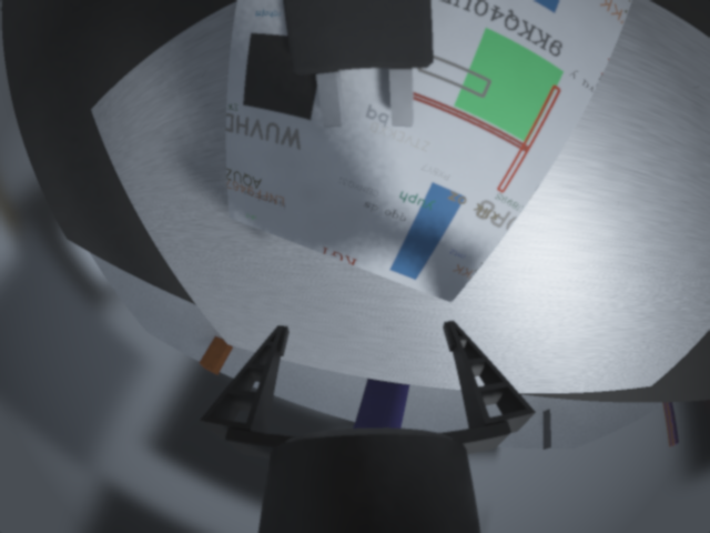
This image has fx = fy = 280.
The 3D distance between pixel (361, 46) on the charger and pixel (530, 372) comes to 25.3 centimetres.
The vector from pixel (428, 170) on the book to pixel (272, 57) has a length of 6.9 centimetres.
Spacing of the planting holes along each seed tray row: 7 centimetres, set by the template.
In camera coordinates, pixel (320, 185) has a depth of 10.7 centimetres.
